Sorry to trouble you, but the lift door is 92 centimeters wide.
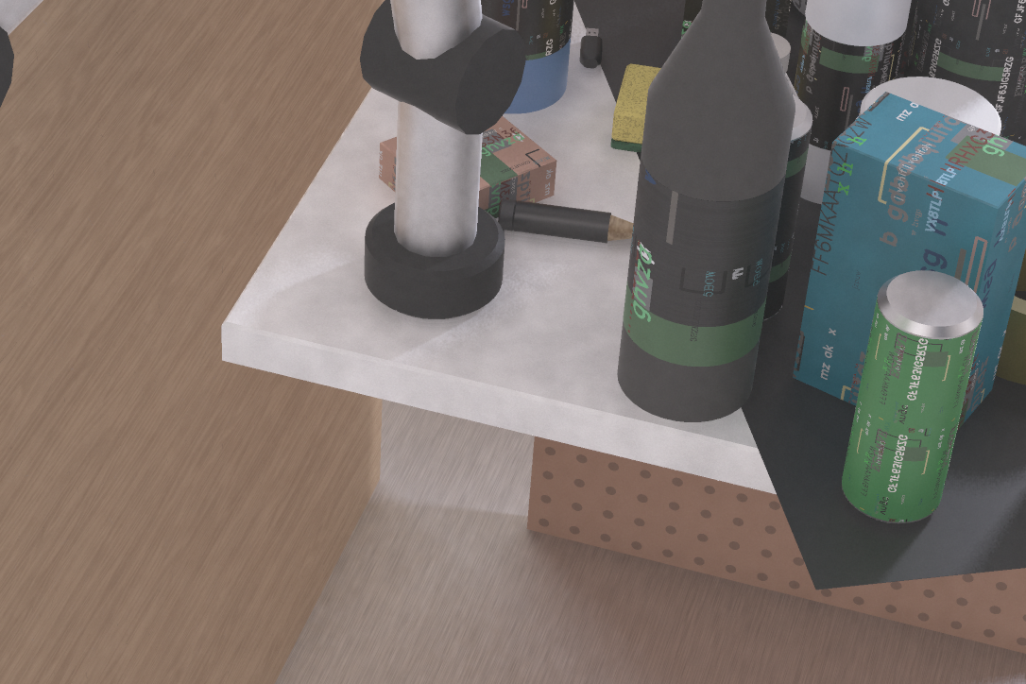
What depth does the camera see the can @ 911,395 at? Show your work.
Physical size ≈ 5.2 cm
Opposite edges: (859, 385), (961, 408)
Apparent size = √((961 - 859)² + (408 - 385)²) = 105 px
Focal length ≈ 2510 px
Distance = focal length × physical size / apparent size = 2510 × 5.2 / 105 = 124.3 cm
